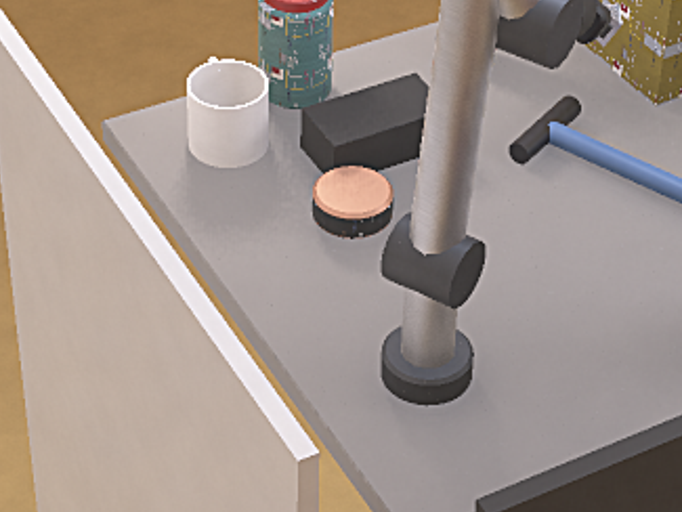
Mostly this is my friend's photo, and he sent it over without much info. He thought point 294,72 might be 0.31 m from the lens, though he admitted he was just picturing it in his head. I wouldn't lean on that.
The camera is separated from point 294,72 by 2.29 m.
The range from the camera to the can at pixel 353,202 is 2.16 m.
